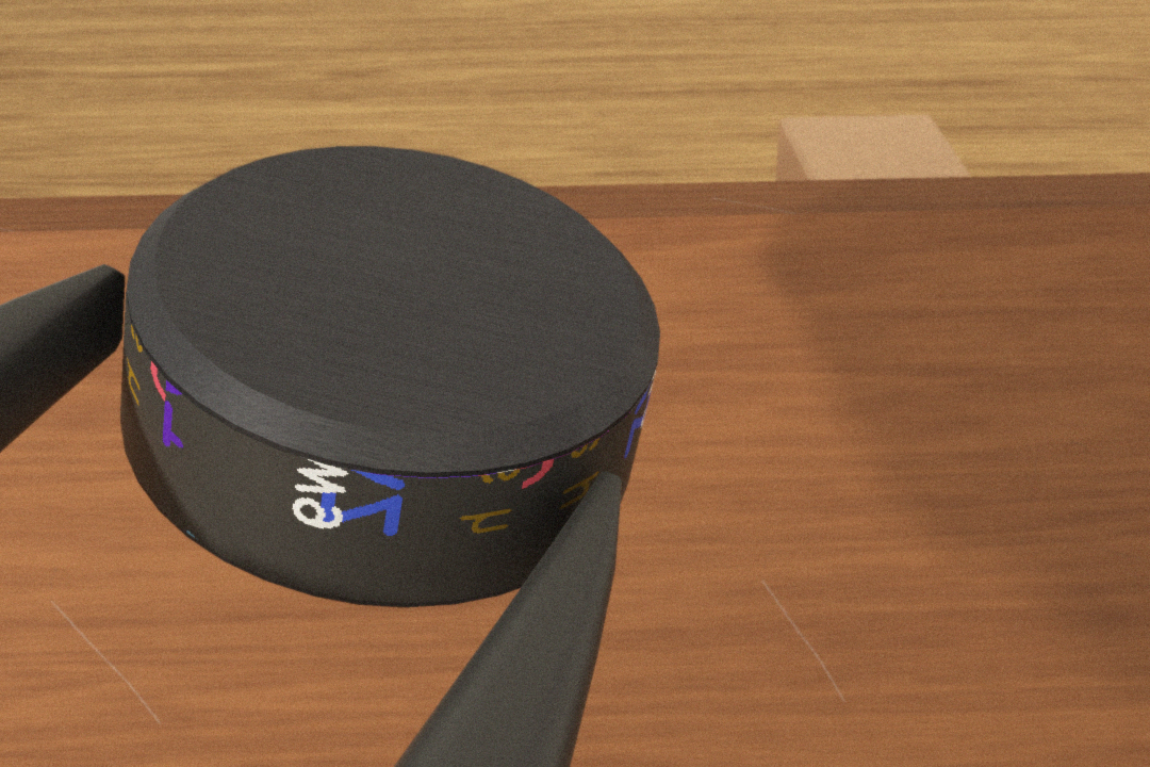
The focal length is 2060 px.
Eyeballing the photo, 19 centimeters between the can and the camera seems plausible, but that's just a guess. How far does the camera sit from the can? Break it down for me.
Physical span ~ 8.1 cm
Edge pixels: (122, 353), (647, 400)
Span in pixels = sqrt((647 - 122)**2 + (400 - 353)**2) = 527 px
Depth = focal length * physical span / span in pixels = 2060 * 8.1 / 527 = 31.7 cm
